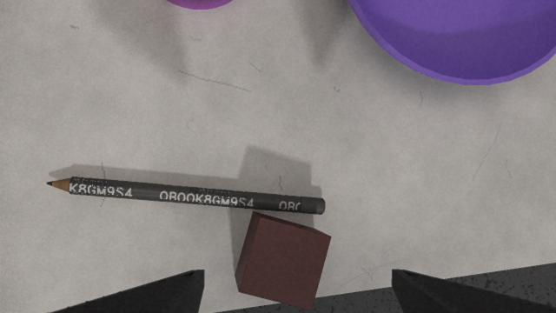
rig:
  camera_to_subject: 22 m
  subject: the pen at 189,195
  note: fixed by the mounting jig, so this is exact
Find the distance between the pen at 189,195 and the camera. About 22.5 cm, going by the photo. Is 22 m a typo?
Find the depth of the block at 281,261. It's about 20.4 cm away.
